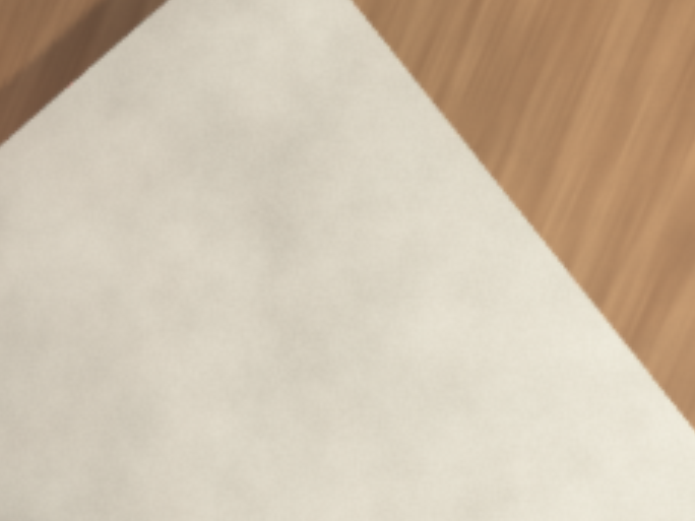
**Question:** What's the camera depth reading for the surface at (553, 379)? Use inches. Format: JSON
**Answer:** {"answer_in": 8.5}

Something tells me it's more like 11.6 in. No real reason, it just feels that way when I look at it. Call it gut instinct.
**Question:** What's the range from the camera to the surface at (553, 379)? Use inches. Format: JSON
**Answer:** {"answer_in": 8.5}

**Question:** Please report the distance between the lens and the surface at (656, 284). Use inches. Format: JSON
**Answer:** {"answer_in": 10.4}

